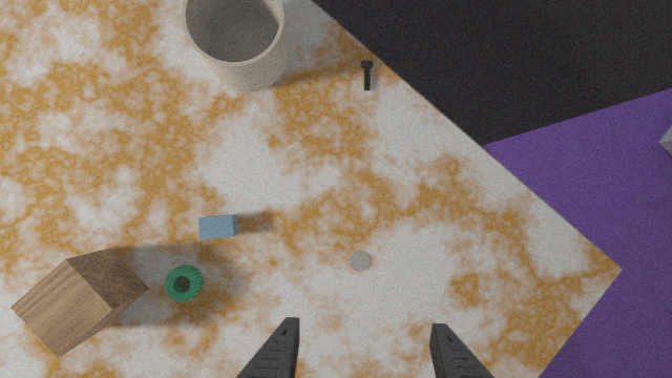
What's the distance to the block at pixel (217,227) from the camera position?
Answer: 390 millimeters
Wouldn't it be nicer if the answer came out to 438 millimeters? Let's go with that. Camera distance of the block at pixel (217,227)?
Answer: 390 millimeters
